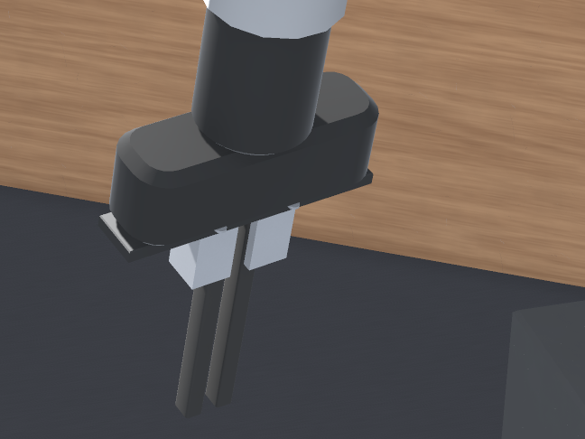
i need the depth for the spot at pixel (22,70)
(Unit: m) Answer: ~3.844 m
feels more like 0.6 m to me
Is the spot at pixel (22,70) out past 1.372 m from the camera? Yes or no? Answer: Yes
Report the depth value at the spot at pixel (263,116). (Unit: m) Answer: ~1.082 m
